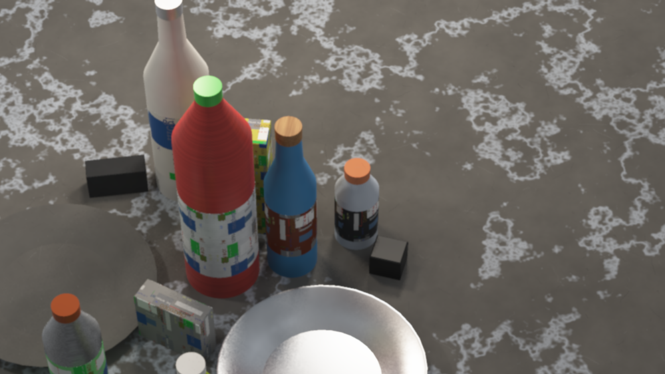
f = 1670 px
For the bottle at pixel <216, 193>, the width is 9cm.
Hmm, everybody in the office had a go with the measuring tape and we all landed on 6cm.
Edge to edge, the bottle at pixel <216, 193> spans 6cm.
